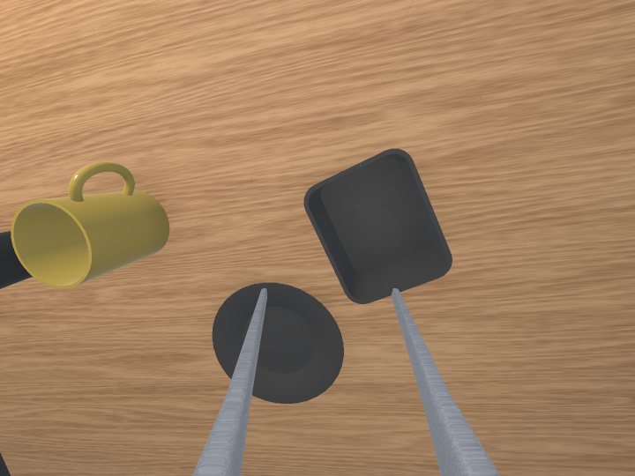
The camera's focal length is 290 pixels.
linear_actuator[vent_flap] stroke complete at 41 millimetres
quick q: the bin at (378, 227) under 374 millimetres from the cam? yes
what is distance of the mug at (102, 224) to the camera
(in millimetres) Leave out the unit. 278
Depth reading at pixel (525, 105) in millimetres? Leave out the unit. 279
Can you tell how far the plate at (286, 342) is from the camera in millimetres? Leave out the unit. 376
